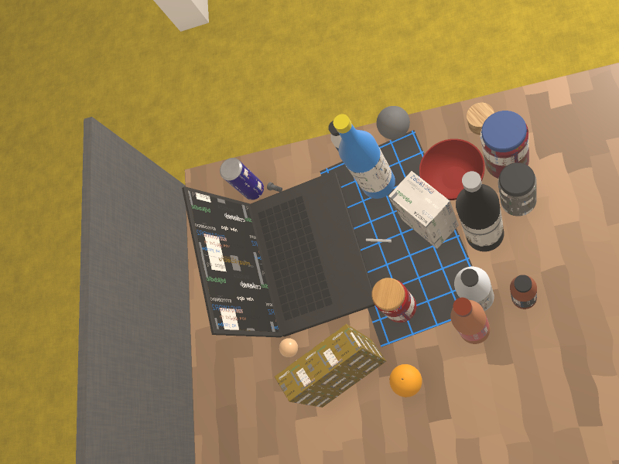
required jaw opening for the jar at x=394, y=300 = 6 centimetres
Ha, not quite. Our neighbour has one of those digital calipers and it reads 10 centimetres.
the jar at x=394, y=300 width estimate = 10 centimetres
